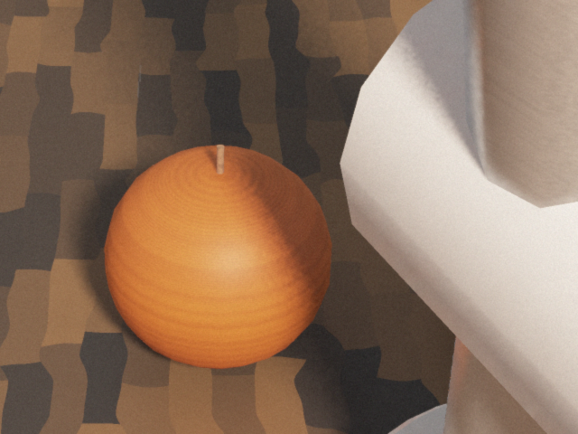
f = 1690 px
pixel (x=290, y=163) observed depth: 68.9 cm.
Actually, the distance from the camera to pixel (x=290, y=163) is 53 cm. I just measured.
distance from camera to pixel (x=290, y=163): 53 cm.
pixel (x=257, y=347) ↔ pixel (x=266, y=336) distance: 0.4 cm.
